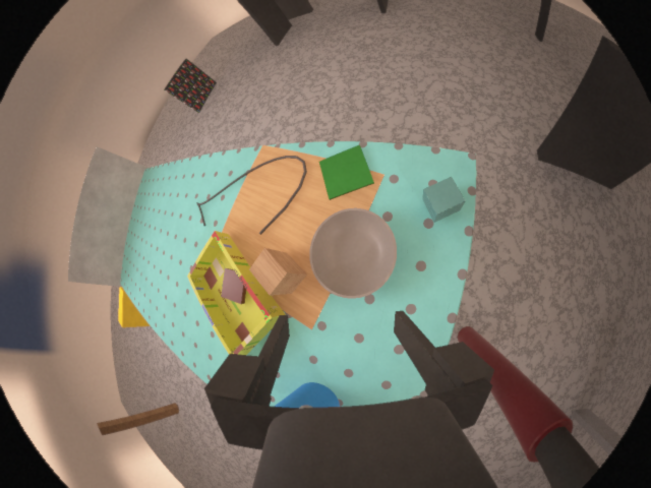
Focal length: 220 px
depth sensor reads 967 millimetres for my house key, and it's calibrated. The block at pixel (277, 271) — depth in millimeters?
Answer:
It's roughly 269 millimetres from the lens.
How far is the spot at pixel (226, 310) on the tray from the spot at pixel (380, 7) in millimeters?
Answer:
Estimated: 2678 millimetres.
